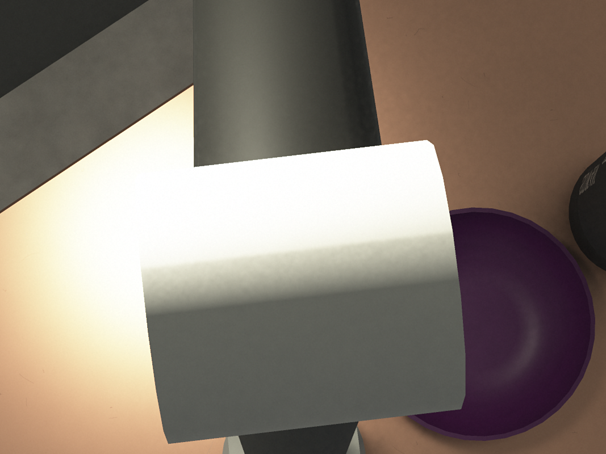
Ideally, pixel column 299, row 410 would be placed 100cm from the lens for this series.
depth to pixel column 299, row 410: 48.4cm.
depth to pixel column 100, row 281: 128.5cm.
